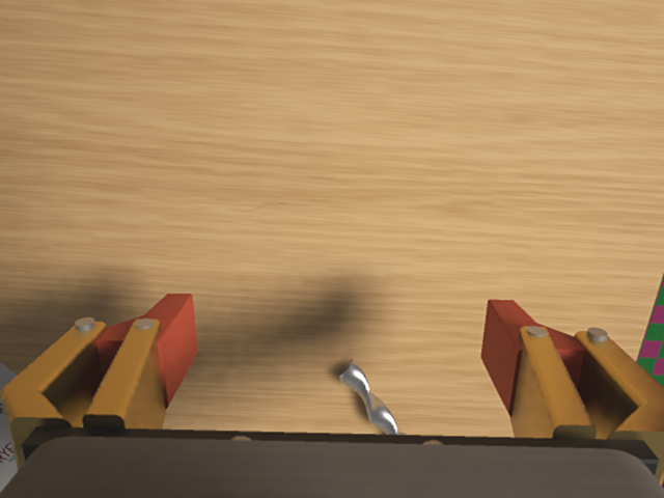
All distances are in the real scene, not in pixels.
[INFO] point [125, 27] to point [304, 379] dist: 16.1 centimetres
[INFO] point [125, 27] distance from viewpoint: 18.4 centimetres
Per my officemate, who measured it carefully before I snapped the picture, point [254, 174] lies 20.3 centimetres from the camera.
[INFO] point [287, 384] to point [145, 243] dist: 8.9 centimetres
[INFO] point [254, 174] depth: 20.3 centimetres
